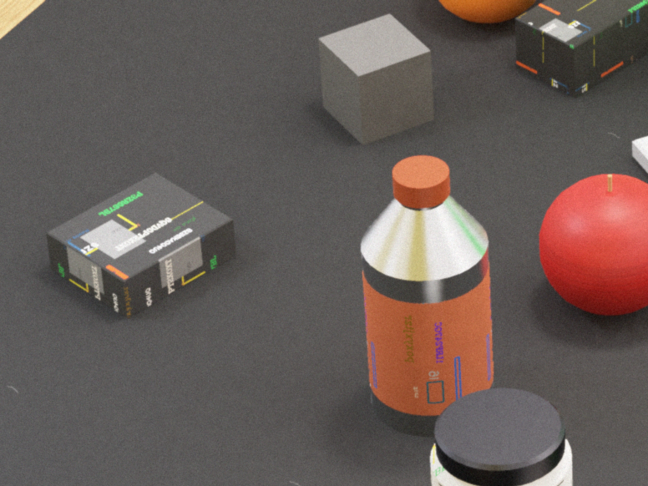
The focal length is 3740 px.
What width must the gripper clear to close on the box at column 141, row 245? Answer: 0.3 ft
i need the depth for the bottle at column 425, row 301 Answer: 6.5 ft
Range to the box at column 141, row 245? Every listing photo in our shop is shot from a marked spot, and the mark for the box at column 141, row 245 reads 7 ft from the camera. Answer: 7 ft
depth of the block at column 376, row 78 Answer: 7.3 ft
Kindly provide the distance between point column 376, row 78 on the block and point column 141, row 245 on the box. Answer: 0.6 ft
